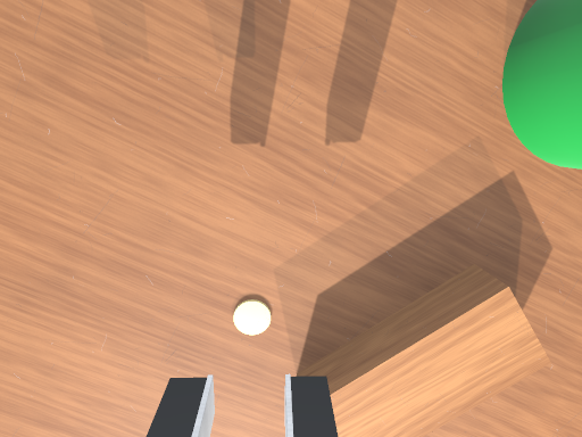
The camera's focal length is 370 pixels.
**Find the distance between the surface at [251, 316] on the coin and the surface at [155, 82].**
5 in.

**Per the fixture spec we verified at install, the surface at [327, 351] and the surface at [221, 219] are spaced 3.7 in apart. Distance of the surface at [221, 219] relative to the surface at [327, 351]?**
3.7 in.

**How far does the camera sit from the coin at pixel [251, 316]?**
7.6 in.

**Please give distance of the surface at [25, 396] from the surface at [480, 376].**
9.4 in.

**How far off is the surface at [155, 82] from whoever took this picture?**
6.5 in.

